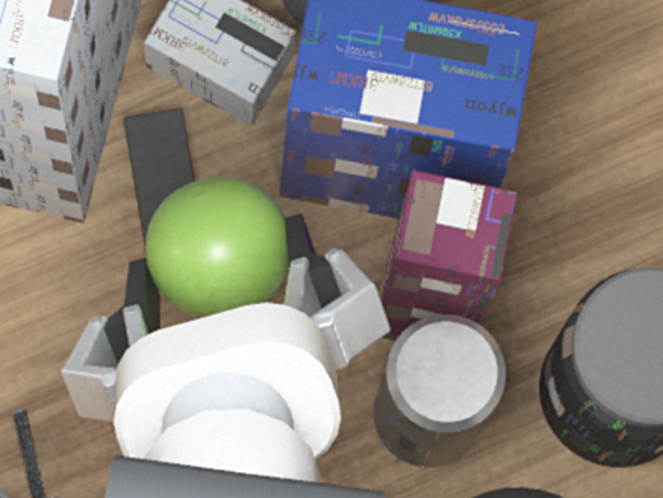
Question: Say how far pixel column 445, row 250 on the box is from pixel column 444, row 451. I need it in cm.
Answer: 15.8 cm.

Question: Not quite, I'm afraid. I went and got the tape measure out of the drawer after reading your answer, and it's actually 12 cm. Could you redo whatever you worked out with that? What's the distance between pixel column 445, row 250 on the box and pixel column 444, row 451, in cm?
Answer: 12 cm.

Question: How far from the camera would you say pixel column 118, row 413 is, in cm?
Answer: 96.2 cm.

